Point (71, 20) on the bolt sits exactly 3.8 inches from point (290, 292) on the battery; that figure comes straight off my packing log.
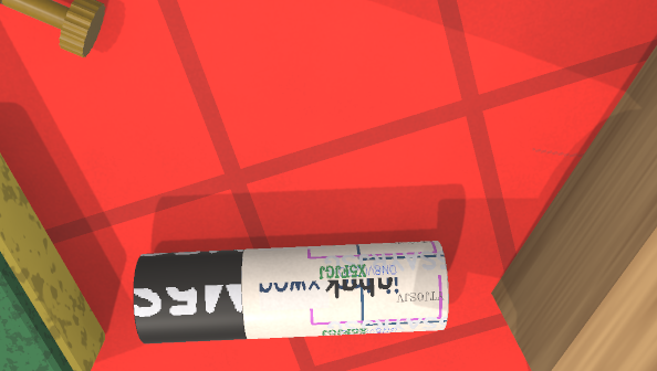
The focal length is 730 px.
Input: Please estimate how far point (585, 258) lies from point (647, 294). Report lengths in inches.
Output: 0.8
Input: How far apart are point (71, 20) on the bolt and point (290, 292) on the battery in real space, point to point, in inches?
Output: 3.8
